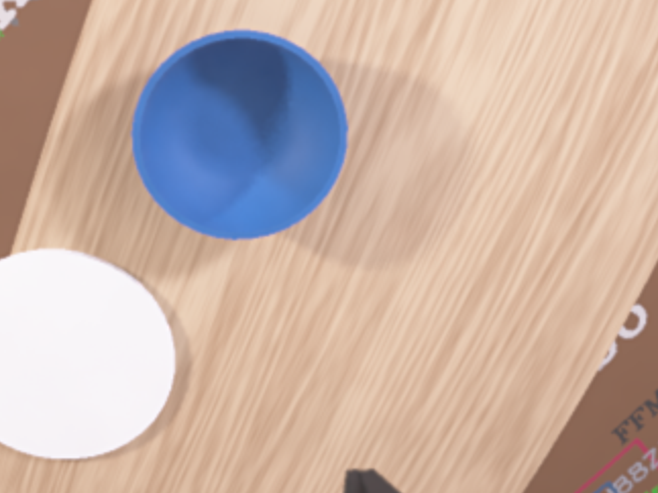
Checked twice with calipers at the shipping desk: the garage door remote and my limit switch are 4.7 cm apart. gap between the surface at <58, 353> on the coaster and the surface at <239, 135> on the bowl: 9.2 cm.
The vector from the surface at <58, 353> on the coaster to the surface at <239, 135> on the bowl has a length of 9.2 cm.
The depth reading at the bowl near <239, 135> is 24.7 cm.
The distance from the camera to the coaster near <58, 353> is 26.2 cm.
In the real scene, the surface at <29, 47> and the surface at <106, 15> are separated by 2.5 cm, point to point.
